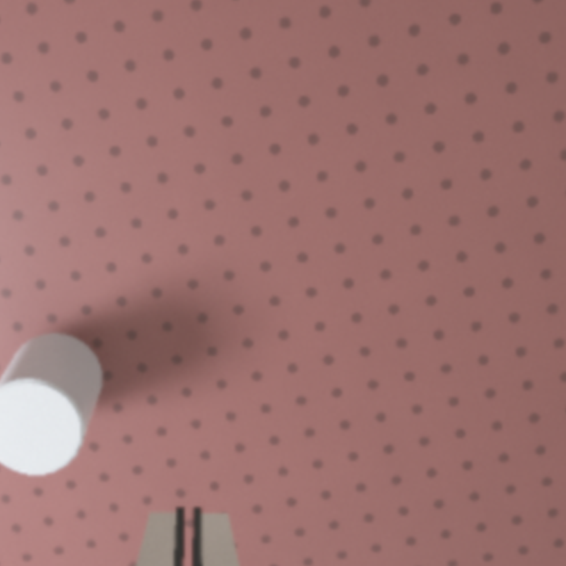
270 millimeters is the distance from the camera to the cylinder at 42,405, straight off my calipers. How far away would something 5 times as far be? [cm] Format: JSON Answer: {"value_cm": 135}
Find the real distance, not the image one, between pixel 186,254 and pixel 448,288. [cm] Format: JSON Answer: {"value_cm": 9.6}
